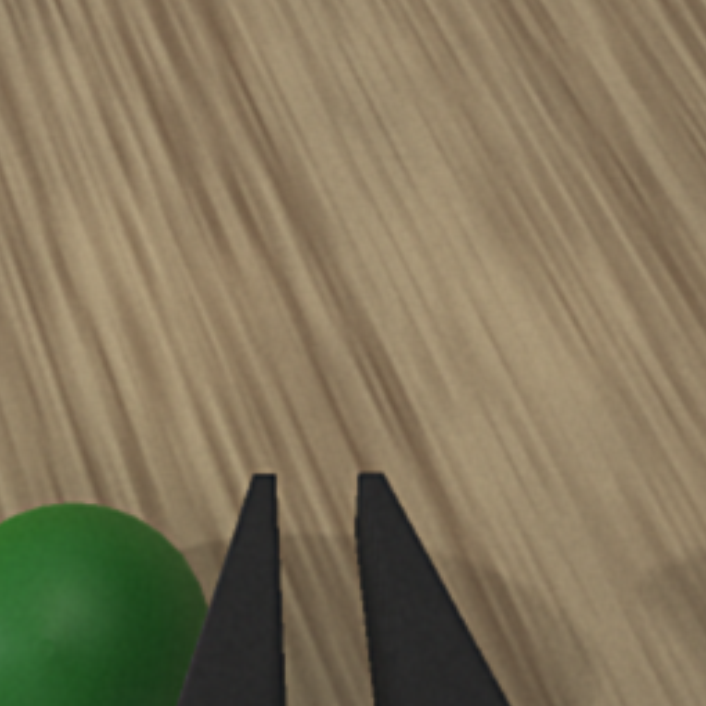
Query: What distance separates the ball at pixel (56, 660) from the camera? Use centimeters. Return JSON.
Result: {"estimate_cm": 10}
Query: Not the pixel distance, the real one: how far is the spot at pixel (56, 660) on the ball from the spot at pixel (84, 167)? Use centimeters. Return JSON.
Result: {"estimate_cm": 8}
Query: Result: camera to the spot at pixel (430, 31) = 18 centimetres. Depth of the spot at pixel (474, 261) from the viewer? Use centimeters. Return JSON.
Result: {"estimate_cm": 17}
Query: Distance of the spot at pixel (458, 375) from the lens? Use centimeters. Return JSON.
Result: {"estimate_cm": 16}
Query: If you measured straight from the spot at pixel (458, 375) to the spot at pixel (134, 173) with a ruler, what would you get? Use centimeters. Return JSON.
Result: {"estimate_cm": 6}
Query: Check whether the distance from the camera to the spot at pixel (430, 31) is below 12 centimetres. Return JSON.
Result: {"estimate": false}
